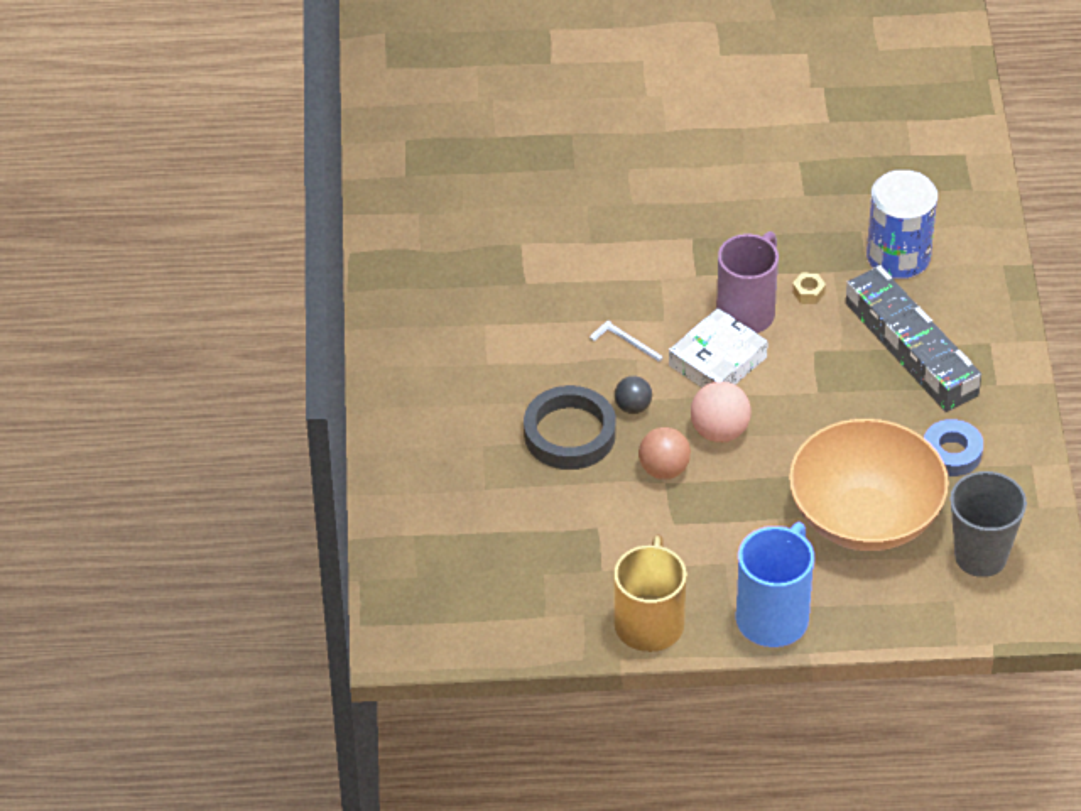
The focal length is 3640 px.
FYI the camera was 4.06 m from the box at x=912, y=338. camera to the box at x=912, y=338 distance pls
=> 4.06 m
